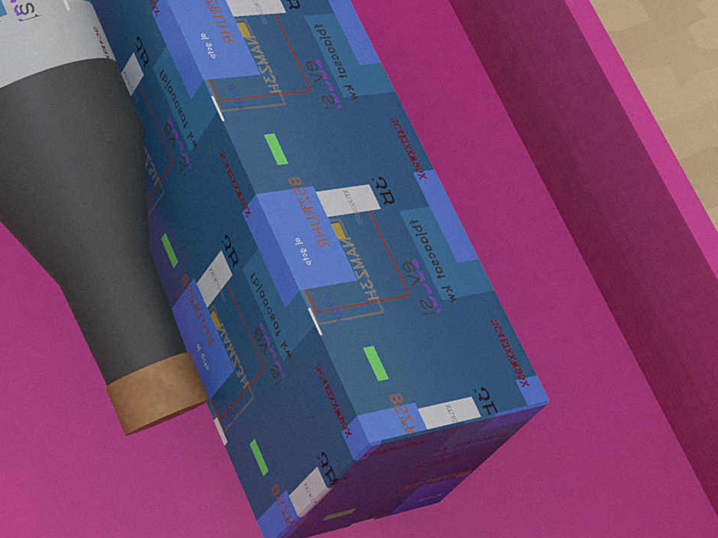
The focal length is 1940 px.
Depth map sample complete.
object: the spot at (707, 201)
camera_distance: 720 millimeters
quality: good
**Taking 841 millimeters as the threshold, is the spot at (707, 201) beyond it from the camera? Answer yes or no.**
No.

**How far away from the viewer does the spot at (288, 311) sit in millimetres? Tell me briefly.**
602 millimeters from the camera.

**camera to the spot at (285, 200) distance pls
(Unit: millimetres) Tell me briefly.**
612 millimeters.

